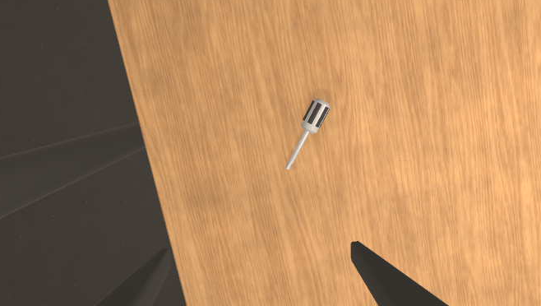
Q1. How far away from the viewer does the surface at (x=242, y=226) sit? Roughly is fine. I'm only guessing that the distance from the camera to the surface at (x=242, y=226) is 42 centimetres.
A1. About 47 centimetres.

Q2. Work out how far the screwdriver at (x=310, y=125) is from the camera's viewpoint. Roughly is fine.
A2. About 42 centimetres.

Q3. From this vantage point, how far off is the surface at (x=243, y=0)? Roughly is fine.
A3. About 41 centimetres.

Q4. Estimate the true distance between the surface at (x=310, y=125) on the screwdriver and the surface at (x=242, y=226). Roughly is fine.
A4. About 17 centimetres.

